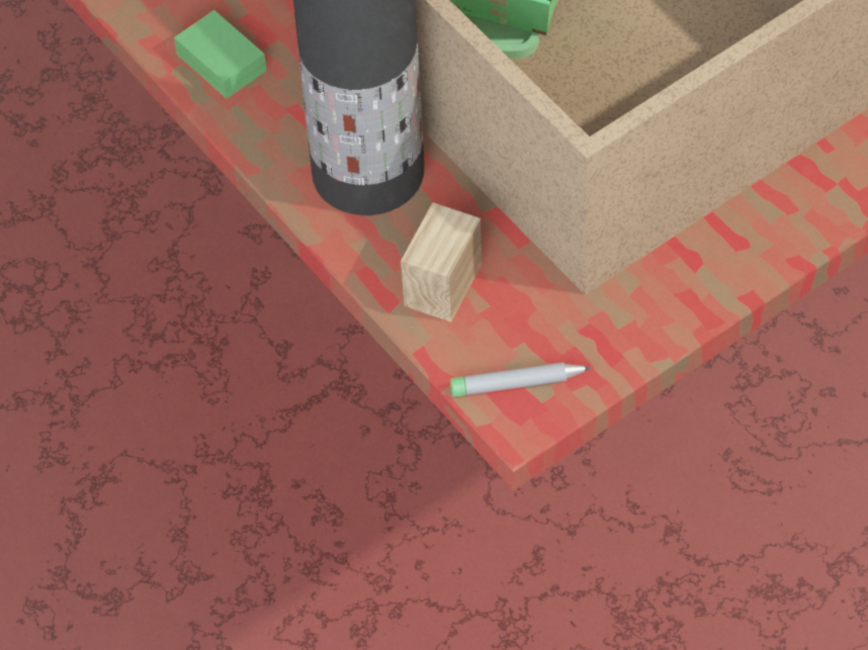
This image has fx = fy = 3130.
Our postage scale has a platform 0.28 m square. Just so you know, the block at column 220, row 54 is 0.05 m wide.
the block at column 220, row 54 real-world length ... 0.07 m
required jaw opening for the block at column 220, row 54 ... 0.05 m
